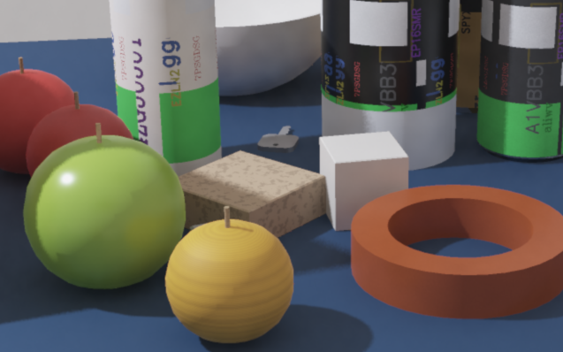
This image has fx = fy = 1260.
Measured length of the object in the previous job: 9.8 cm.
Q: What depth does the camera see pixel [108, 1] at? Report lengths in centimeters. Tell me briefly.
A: Estimated at 495.9 cm.
